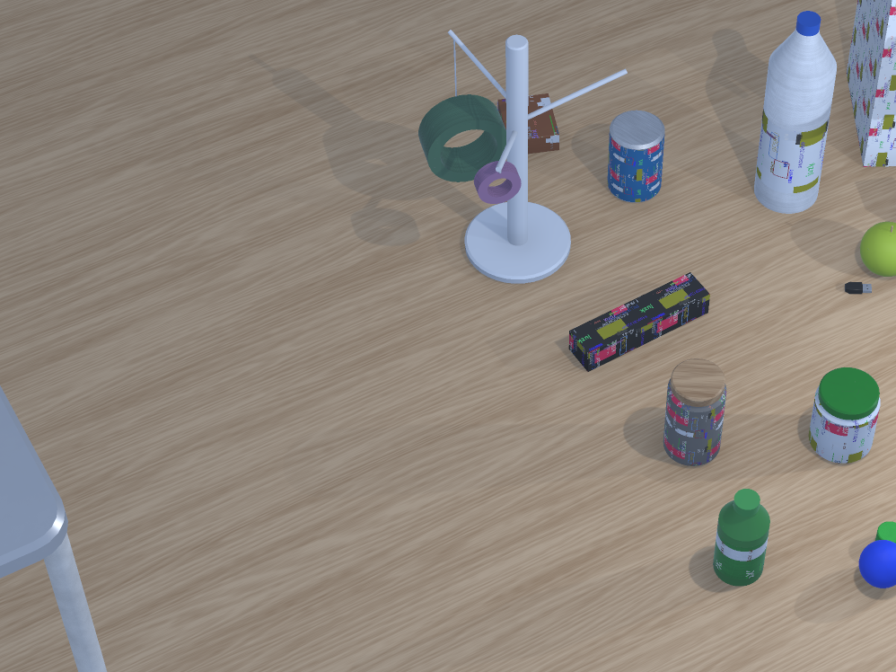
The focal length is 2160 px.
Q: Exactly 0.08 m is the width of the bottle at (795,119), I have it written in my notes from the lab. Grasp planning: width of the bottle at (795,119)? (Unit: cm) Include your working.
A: True size ≈ 8.0 cm (given)
Answer: 8.0 cm
